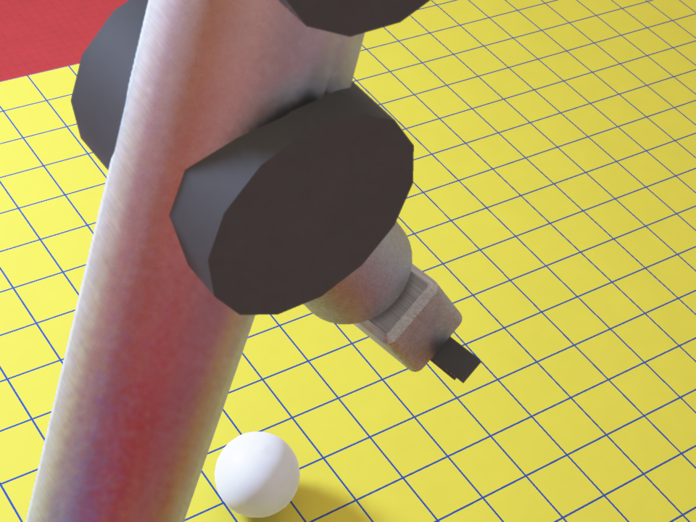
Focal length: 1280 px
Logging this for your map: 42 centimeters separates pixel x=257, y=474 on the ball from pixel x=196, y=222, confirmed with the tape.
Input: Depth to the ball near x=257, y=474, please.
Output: Measured from the camera, the ball near x=257, y=474 is 77.5 centimeters away.
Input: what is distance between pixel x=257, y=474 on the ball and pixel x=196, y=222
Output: Measured point to point, pixel x=257, y=474 on the ball and pixel x=196, y=222 are 42 centimeters apart.
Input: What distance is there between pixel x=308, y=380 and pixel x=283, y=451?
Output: As the crow flies, pixel x=308, y=380 to pixel x=283, y=451 is 11.8 centimeters.
